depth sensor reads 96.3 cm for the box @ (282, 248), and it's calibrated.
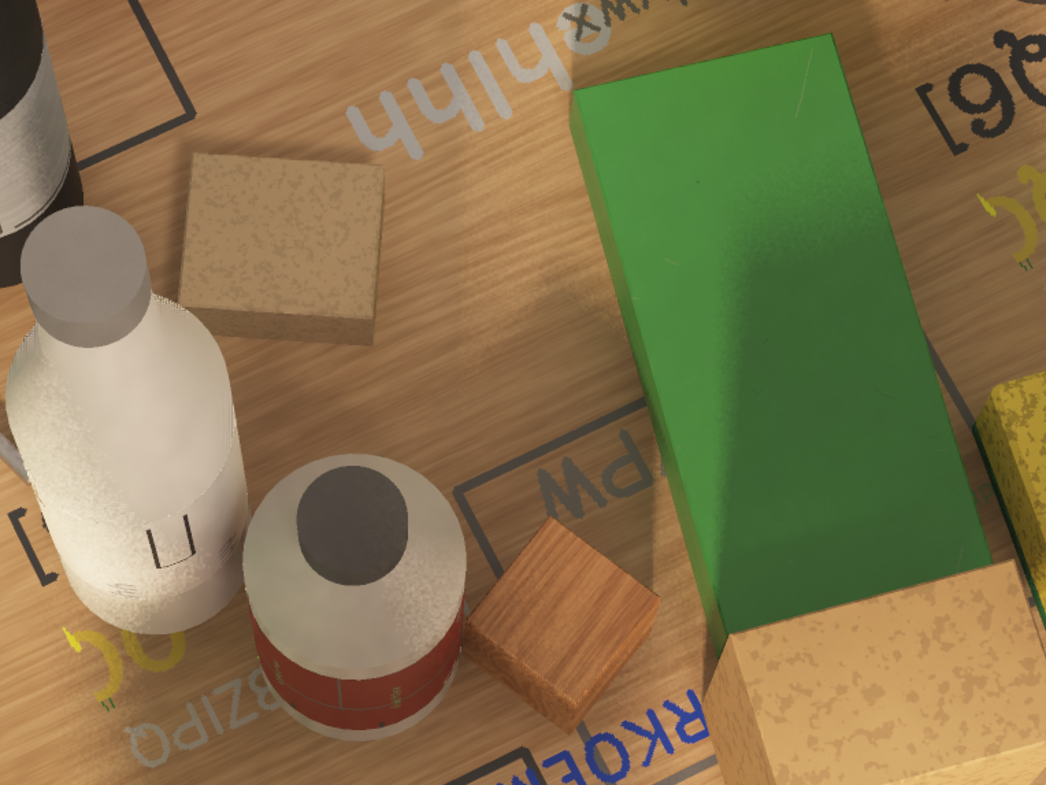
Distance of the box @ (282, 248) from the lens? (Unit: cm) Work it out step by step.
Depth = 96.3 cm (your figure)
No estimate is needed, so the answer is 96.3 cm.
